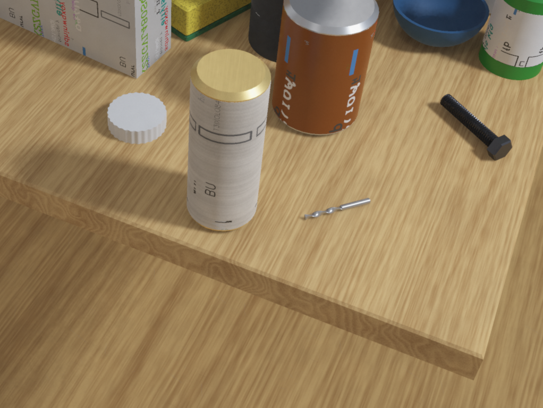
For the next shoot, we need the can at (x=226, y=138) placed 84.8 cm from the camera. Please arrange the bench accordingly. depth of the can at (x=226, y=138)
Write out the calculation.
True span ≈ 5.1 cm
Edge pixels: (189, 138), (264, 141)
Span in the image = √((264 − 189)² + (141 − 138)²) = 75 px
Focal length ≈ 890 px
Depth = focal length × true span ÷ span in the image = 890 × 5.1 ÷ 75 = 60.5 cm
